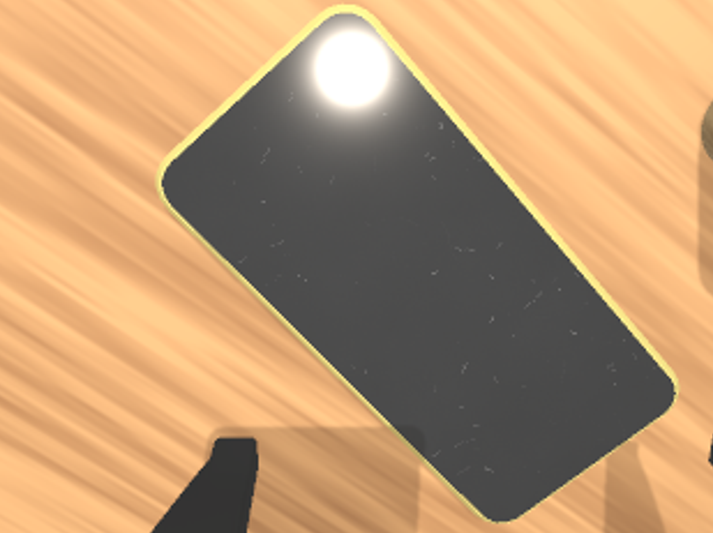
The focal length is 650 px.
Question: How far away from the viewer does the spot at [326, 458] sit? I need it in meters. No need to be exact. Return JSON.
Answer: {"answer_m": 0.21}

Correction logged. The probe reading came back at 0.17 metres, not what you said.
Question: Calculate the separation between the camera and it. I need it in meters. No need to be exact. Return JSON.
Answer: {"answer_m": 0.17}

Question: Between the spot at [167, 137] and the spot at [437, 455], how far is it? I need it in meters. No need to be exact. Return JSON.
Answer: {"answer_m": 0.1}

